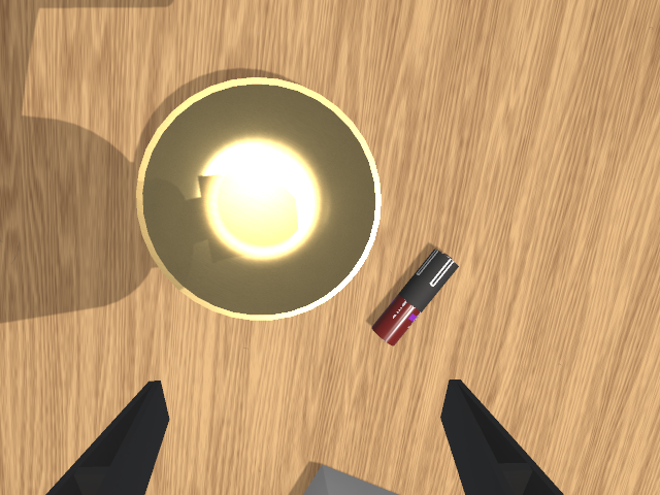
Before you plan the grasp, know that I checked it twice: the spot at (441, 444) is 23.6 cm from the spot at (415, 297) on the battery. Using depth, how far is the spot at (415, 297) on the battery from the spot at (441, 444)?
23.6 cm.
